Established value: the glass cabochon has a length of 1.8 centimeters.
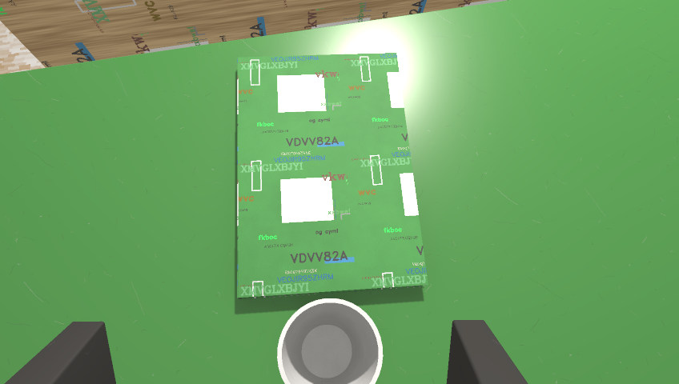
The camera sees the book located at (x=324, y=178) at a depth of 42 centimeters.
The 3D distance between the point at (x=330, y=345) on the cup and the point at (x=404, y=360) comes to 6.6 centimeters.
